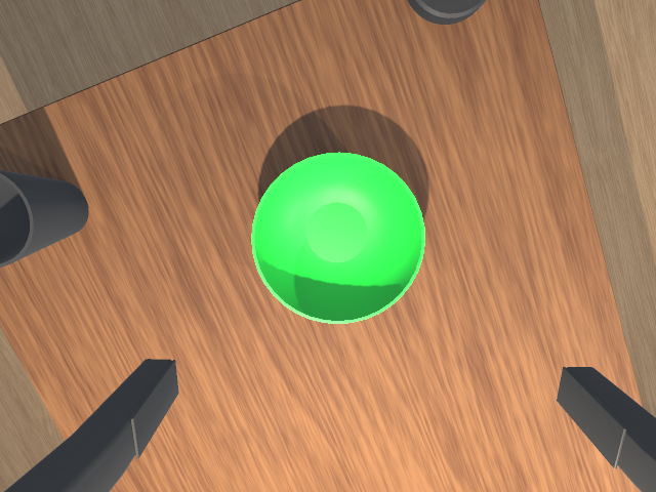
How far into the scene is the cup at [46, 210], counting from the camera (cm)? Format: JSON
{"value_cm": 35}
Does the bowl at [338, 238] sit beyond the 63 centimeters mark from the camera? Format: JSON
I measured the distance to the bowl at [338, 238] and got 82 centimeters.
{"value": true}
